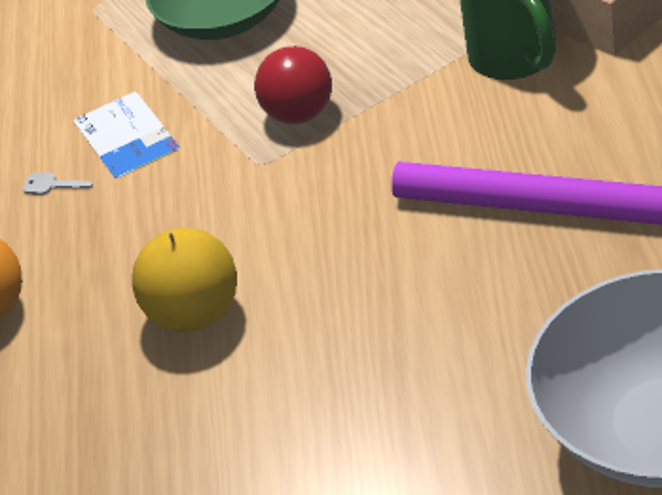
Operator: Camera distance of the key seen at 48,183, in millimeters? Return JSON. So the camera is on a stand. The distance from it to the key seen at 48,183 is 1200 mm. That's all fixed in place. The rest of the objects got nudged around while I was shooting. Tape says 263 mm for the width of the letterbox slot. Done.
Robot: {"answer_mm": 1200}
